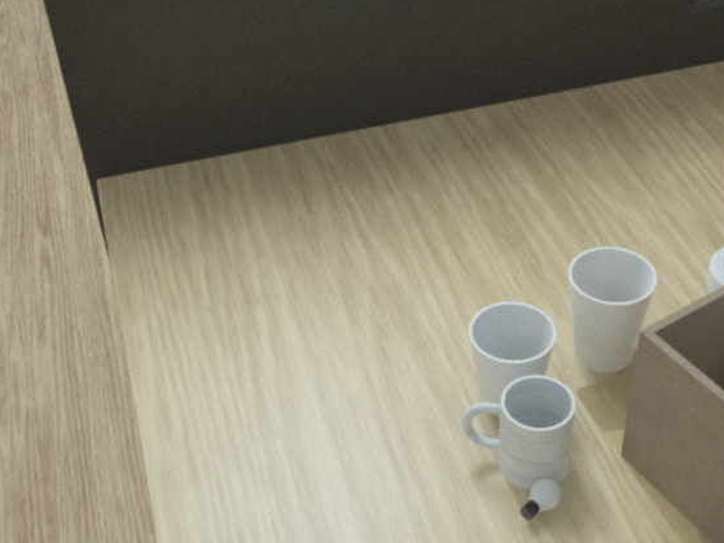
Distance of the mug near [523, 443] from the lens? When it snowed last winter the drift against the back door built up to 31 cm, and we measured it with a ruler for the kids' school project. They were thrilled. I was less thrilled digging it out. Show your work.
Actual size ≈ 9.4 cm
Edge pixels: (499, 459), (571, 391)
Apparent size = √((571 − 499)² + (459 − 391)²) = 99 px
Focal length ≈ 1090 px
Distance = focal length × actual size / apparent size = 1090 × 9.4 / 99 = 103.5 cm
